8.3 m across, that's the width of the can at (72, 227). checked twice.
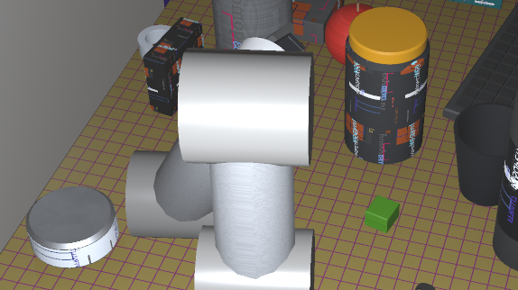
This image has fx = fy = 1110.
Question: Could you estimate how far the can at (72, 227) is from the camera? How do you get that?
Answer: 8.3 m can't be right, so I'll go by the picture.
Physical size ≈ 8.3 cm
Edges: (29, 238), (116, 216)
Size in the image = √((116 - 29)² + (238 - 216)²) = 90 px
Distance = focal length × physical size / size in the image = 1110 × 8.3 / 90 = 102.4 cm
